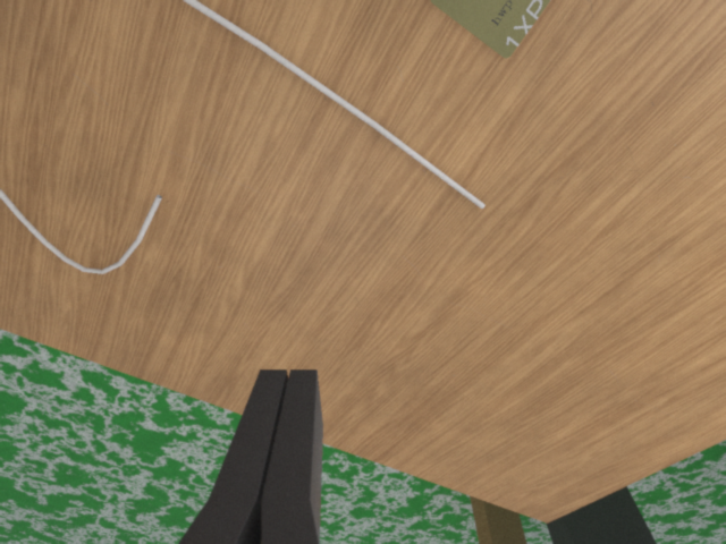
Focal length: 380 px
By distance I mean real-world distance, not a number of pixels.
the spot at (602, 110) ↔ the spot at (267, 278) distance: 25 centimeters
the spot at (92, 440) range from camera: 207 centimeters
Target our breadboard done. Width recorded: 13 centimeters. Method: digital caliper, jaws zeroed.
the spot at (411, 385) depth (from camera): 37.4 centimeters
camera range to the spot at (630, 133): 23.2 centimeters
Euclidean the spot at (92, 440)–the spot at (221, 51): 253.3 centimeters
